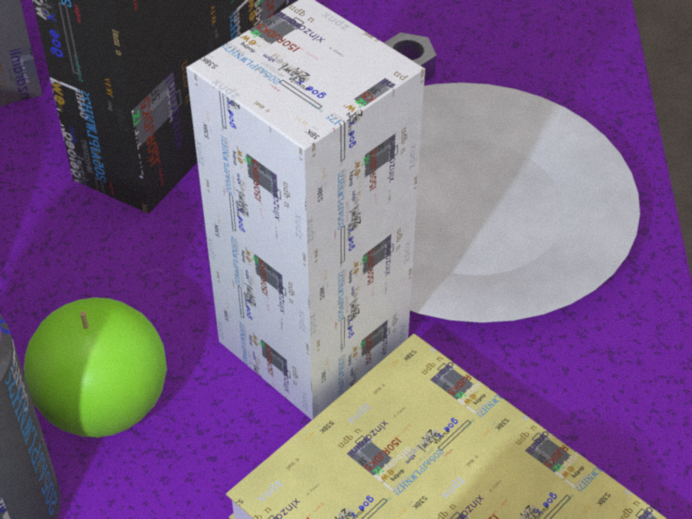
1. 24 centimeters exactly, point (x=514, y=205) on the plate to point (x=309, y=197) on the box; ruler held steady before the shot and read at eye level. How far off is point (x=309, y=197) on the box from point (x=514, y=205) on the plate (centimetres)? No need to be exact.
24 centimeters
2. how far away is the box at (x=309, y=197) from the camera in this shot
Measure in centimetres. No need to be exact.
51 centimeters
